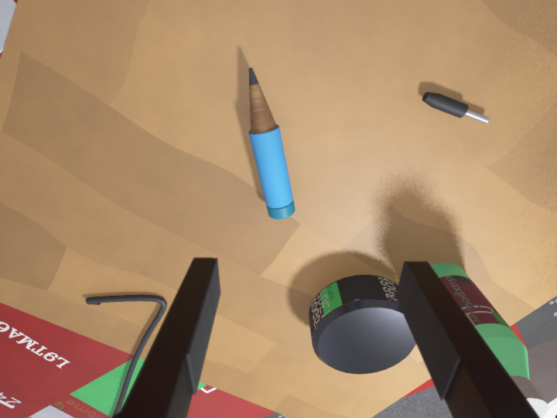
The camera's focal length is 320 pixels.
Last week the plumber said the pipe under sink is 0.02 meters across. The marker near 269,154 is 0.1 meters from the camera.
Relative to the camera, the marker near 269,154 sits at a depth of 0.1 meters.
